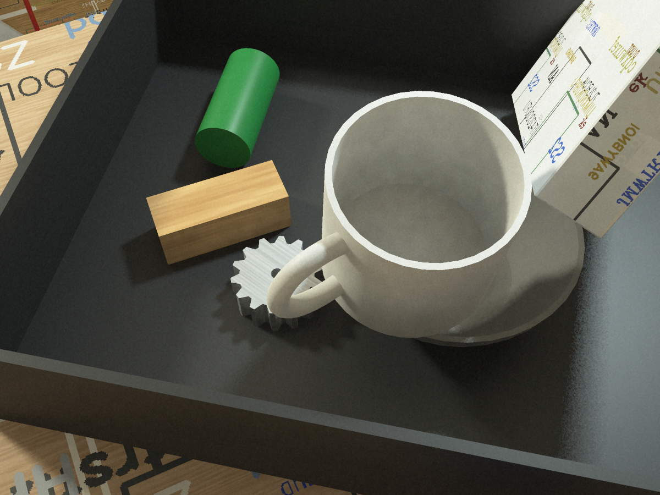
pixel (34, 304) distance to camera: 45.1 cm
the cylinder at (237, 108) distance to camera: 49.4 cm
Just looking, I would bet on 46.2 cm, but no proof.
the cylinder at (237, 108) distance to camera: 49.4 cm
